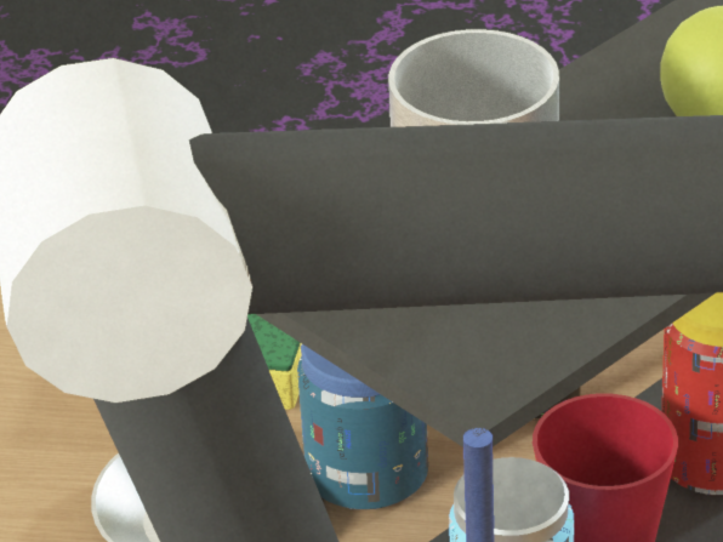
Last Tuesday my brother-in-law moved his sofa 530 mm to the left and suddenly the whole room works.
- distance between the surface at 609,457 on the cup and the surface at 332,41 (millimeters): 1979
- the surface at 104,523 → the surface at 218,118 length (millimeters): 1807
